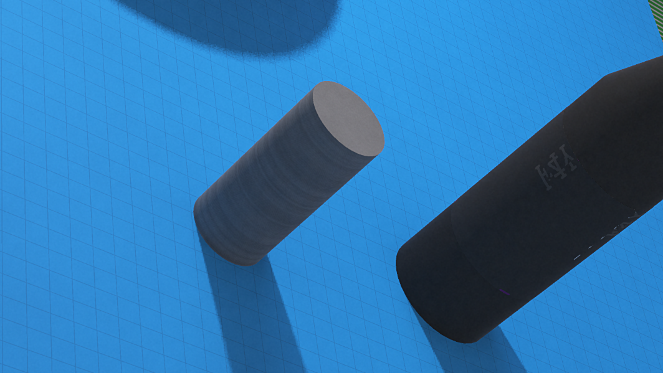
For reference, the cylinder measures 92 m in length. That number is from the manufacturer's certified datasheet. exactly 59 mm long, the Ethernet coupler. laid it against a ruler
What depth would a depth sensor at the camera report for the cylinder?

732 mm

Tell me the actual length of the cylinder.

92 m can't be right. It looks like about 92 mm.

